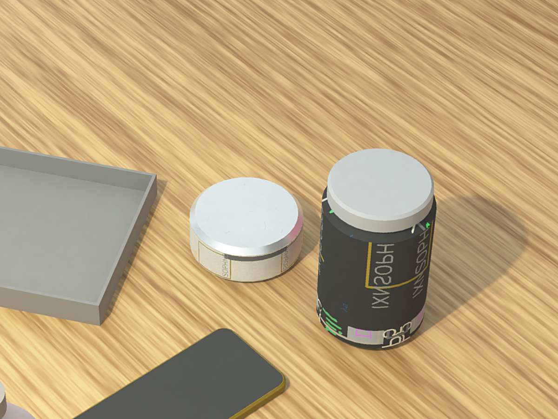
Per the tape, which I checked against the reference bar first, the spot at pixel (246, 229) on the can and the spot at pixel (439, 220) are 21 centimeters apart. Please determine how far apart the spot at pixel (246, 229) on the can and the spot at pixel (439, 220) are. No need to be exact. 21 centimeters.
